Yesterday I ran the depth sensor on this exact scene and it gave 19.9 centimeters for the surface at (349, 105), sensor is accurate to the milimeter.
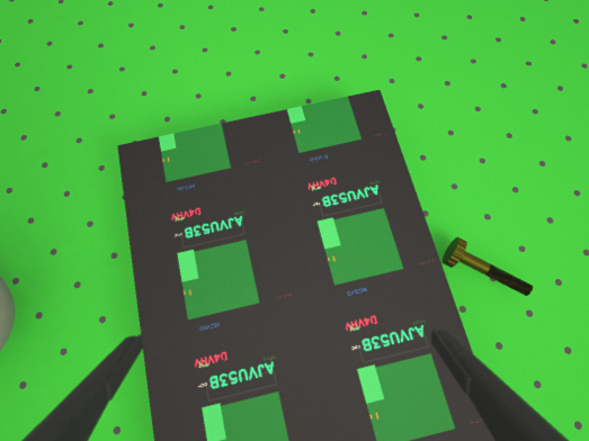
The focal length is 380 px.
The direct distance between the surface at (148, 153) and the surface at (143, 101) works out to 5.7 centimeters.
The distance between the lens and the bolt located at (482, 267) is 19.5 centimeters.
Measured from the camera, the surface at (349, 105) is 19.9 centimeters away.
